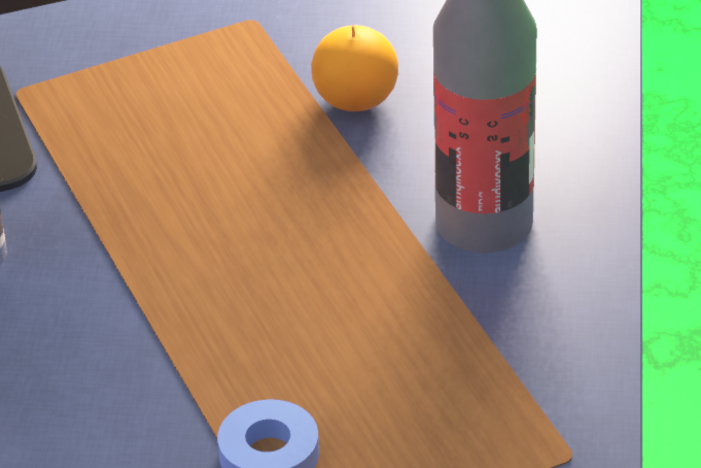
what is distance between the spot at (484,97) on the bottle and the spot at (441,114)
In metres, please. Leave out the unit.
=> 0.05
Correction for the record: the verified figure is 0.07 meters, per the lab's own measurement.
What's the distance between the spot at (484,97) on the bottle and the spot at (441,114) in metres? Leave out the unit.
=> 0.07
